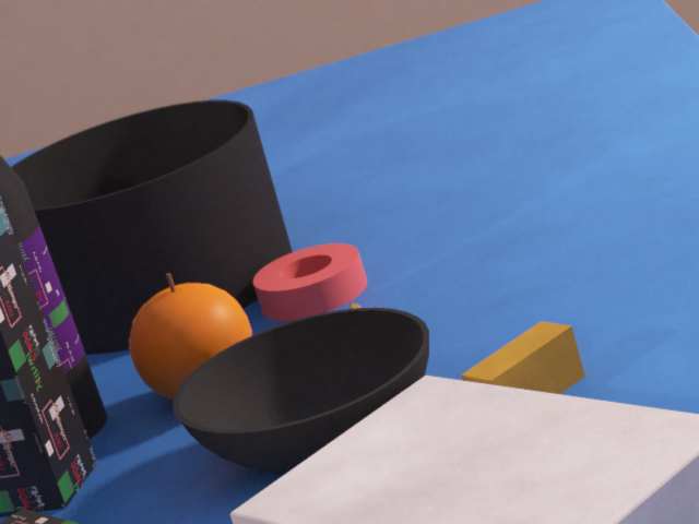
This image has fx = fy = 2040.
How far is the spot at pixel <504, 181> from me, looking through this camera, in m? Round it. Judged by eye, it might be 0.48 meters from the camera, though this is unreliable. 1.29 meters.
